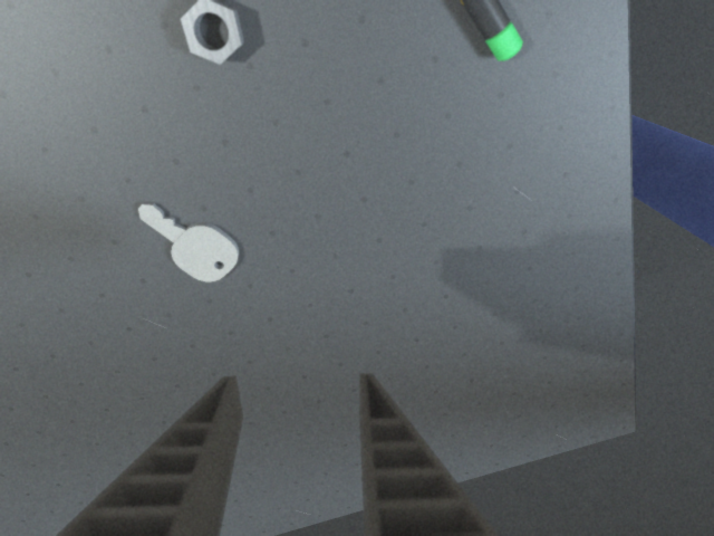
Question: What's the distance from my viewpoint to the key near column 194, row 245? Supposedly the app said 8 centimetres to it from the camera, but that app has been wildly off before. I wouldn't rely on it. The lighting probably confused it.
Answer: 18 centimetres

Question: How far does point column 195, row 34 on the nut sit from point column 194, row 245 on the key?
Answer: 8 centimetres

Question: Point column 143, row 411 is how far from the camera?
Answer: 23 centimetres

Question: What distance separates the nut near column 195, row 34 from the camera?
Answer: 14 centimetres

